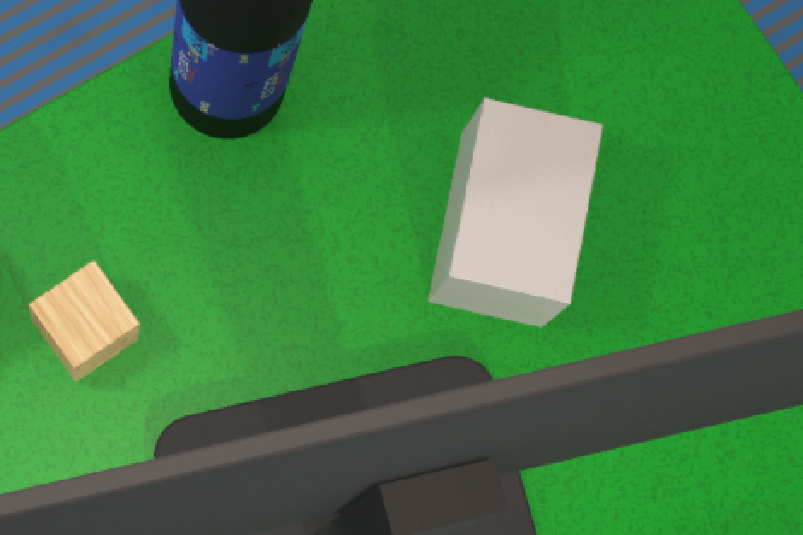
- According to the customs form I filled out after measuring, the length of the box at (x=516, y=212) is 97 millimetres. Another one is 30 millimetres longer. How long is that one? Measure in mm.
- 127 millimetres
